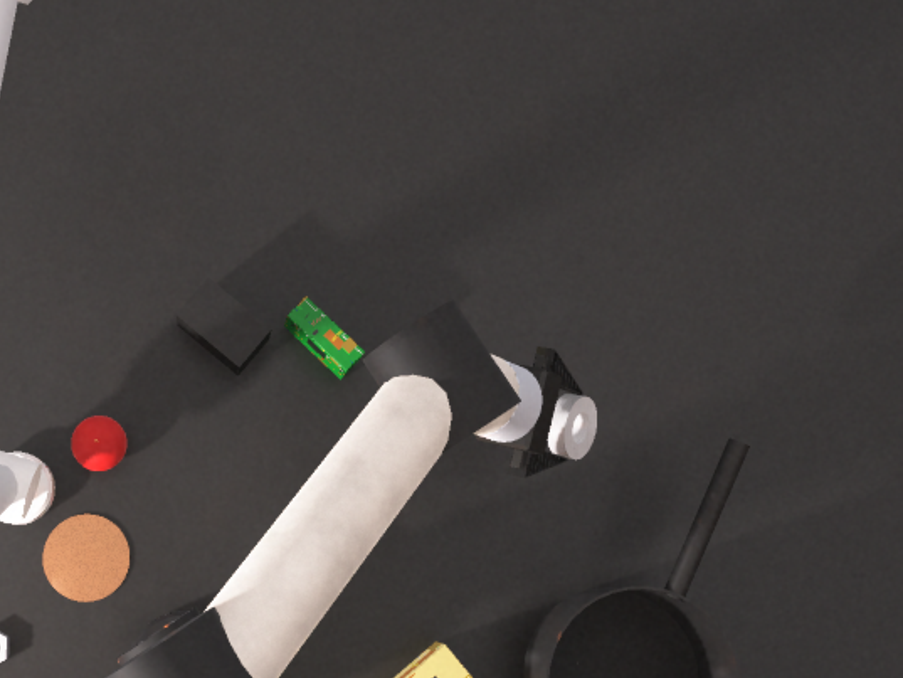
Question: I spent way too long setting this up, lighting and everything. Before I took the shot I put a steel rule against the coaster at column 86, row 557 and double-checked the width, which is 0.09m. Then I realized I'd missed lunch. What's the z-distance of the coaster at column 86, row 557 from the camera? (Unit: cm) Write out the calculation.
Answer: True size = 9.0 cm (from the question)
Endpoints: (42, 558), (128, 558)
Apparent size = 128 - 42 = 86 px
Focal length ≈ 1370 px
Depth = focal length * true size / apparent size = 1370 * 9.0 / 86 = 143.4 cm
